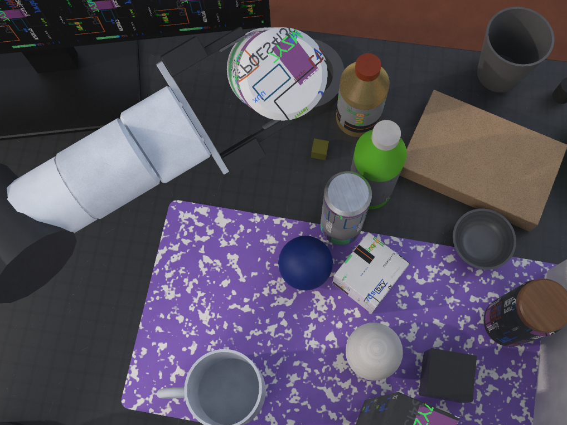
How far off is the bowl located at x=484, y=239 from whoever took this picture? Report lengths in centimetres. ~83.9 cm
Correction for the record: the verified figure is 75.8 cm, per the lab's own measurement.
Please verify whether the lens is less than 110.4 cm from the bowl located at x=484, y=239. Yes
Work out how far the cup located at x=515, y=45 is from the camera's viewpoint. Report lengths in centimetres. ~80.8 cm
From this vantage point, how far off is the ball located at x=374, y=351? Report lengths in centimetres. ~66.8 cm
